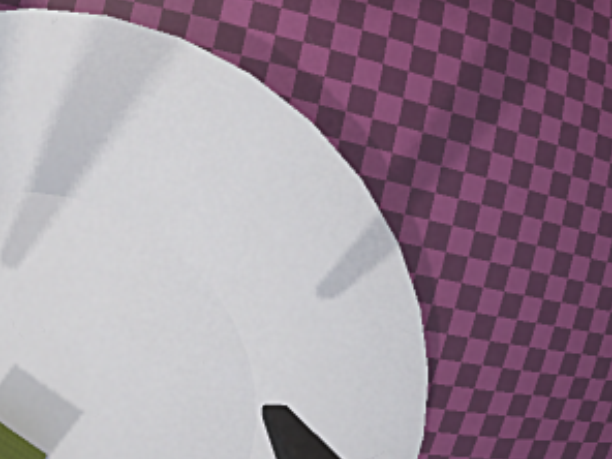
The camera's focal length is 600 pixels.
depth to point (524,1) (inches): 7.4
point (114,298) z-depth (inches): 6.6
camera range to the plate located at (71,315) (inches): 6.5
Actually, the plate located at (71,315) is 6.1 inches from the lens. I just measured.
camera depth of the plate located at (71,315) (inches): 6.1
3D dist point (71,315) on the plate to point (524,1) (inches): 6.6
